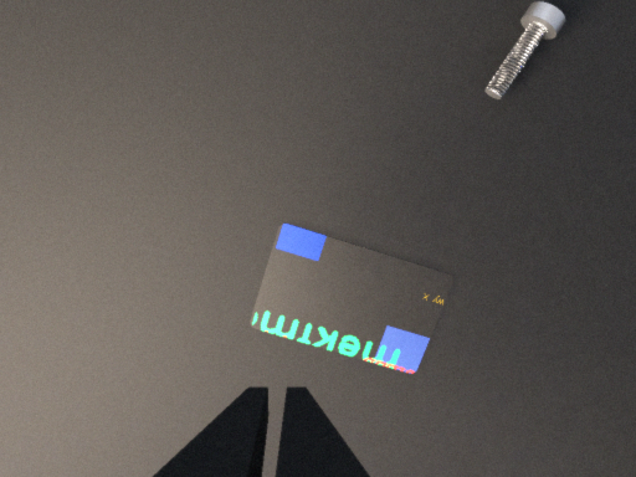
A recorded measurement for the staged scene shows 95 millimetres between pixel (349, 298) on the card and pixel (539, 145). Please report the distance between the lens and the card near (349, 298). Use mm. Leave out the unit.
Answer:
177
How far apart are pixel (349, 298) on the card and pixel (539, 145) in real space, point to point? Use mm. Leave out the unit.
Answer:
95
